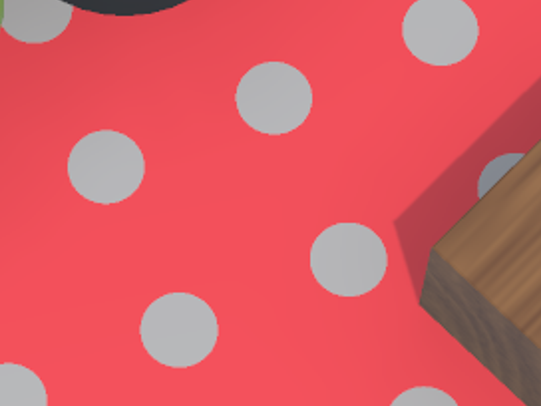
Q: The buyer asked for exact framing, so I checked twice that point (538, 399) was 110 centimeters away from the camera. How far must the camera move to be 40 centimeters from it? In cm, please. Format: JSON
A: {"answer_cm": 70}
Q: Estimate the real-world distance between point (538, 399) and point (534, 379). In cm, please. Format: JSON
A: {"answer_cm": 1.1}
